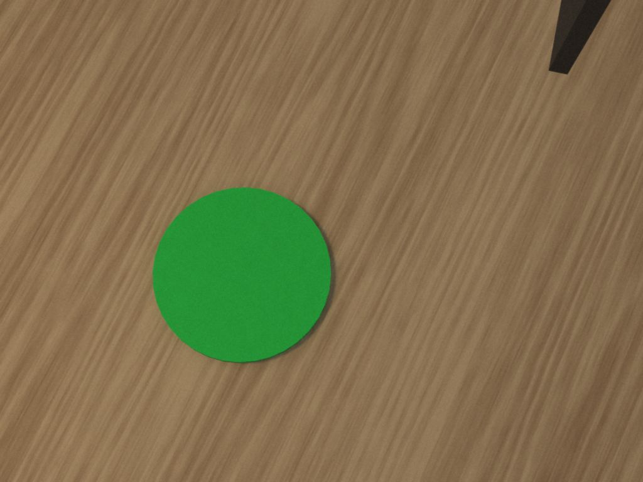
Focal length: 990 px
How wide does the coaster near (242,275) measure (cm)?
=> About 9 cm.
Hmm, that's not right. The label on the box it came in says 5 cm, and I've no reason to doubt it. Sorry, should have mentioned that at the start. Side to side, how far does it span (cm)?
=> 5 cm, going by the figure you gave.
